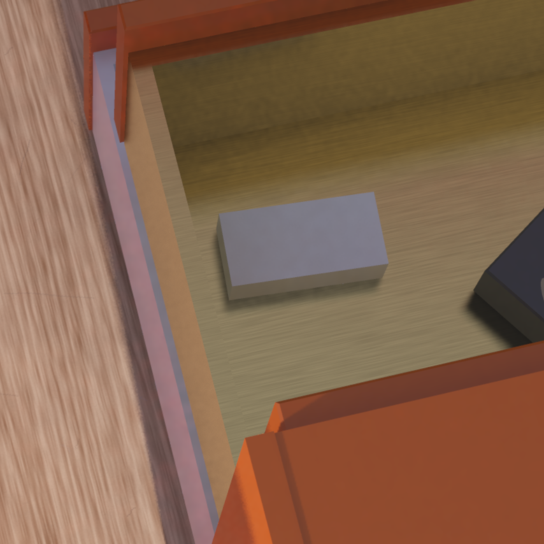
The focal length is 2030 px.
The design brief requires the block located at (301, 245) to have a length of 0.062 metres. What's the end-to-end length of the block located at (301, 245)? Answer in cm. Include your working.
Depth ≈ 89.4 cm
Edges: (221, 257), (382, 233)
Size in the image = √((382 − 221)² + (257 − 233)²) = 163 px
True size = depth × size in the image ÷ focal length = 89.4 × 163 ÷ 2030 = 7.2 cm
